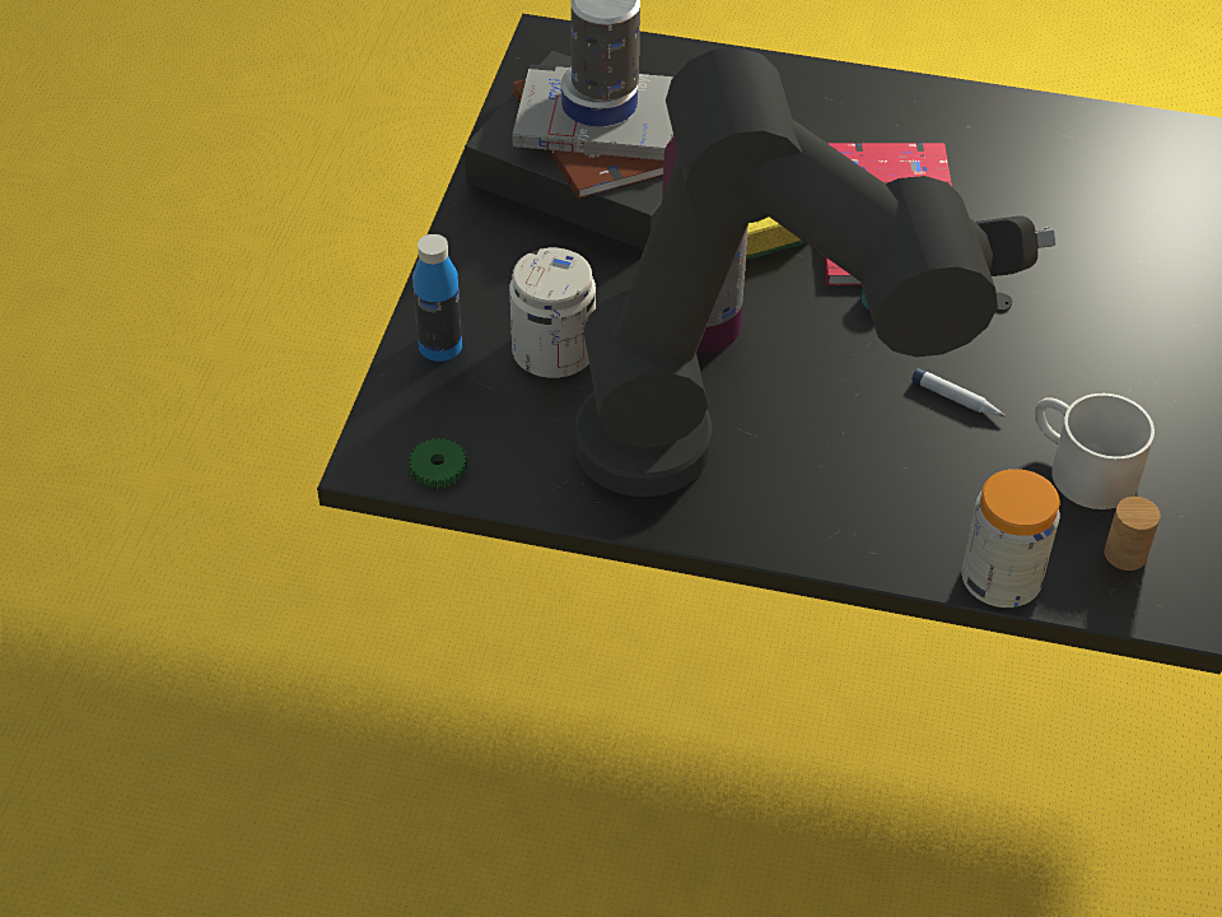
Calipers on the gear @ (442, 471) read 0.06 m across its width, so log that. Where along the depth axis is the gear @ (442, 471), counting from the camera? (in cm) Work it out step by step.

Actual size ~ 6.0 cm (from the question)
Edge pixels: (409, 462), (466, 462)
Size in pixels = 466 - 409 = 57 px
Focal length ~ 2080 px
Distance from the camera = focal length * actual size / size in pixels = 2080 * 6.0 / 57 = 218.9 cm
